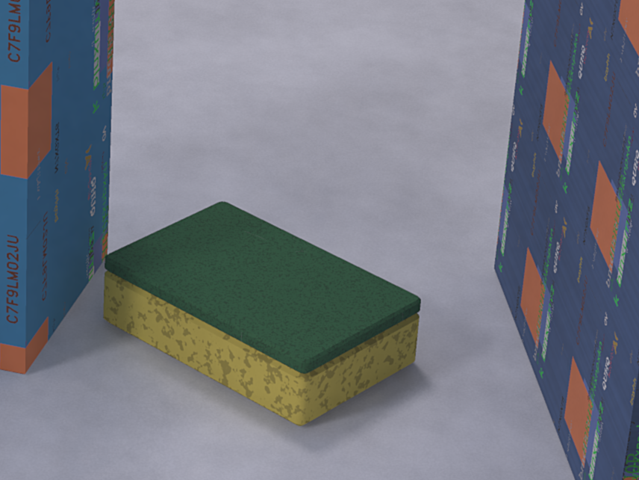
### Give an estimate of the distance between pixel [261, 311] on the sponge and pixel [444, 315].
3.7in

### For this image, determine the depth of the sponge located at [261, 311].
37in

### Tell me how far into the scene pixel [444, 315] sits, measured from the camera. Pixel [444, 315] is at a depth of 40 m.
That 40 m doesn't fit this picture. I'd estimate 39.5in.

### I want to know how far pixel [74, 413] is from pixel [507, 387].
6.4in

